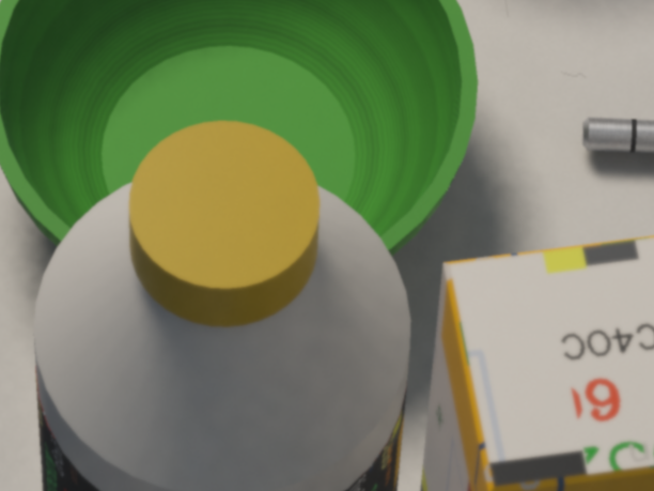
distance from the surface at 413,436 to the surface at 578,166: 6.6 centimeters
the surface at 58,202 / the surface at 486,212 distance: 8.2 centimeters
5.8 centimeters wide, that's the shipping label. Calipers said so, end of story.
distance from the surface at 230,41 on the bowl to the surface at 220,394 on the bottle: 16.6 centimeters
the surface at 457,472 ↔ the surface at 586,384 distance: 3.3 centimeters
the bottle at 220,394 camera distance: 75.3 centimeters
